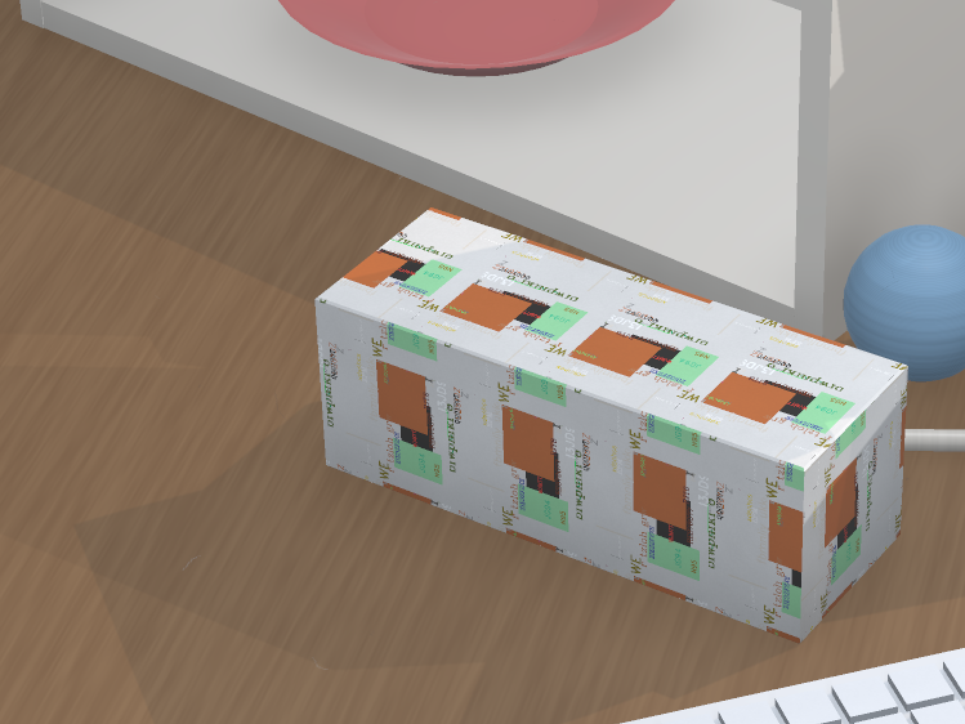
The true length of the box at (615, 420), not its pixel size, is 210 mm.
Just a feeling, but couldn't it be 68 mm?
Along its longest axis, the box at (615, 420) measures 210 mm.
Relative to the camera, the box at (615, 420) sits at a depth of 1139 mm.
